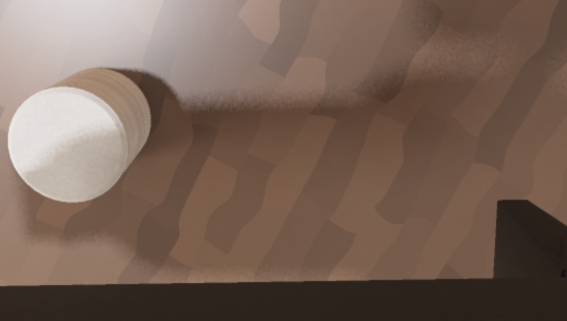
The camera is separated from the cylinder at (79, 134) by 14.3 centimetres.
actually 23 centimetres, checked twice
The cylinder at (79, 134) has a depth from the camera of 23 centimetres.
